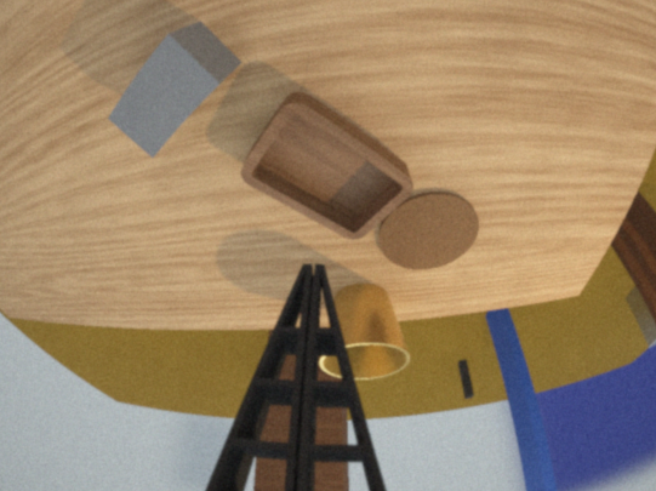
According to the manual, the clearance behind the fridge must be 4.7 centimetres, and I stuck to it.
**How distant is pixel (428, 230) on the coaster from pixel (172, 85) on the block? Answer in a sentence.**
I'd say 22.1 centimetres.

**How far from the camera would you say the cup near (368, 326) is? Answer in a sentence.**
It's about 28.1 centimetres away.

